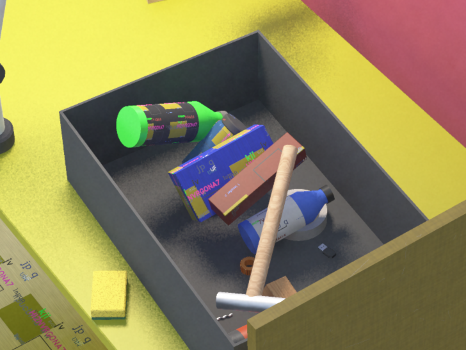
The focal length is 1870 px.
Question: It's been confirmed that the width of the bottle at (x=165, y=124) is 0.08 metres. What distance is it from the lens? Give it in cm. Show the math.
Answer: Real size = 8.0 cm, as given
Edge pixels: (170, 103), (173, 143)
Size in pixels = sqrt((173 - 170)^2 + (143 - 103)^2) = 40 px
Depth = focal length * real size / size in pixels = 1870 * 8.0 / 40 = 374.0 cm
